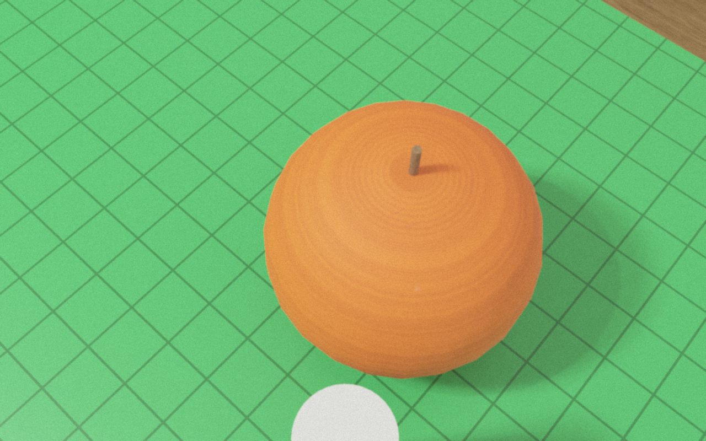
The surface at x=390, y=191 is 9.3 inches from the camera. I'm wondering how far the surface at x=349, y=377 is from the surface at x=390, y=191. 4.1 inches.
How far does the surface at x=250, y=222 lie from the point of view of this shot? 13.4 inches.
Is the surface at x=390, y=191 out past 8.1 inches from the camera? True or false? True.
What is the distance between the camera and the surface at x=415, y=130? 9.8 inches.
